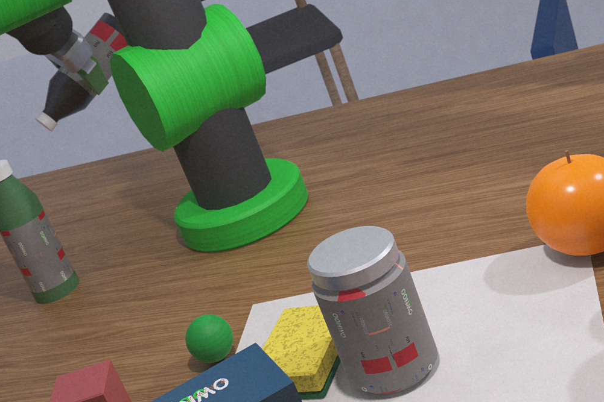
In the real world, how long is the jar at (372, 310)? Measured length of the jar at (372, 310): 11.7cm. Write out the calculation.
Real span ≈ 11.7 cm, as given
So the length is 11.7 cm.
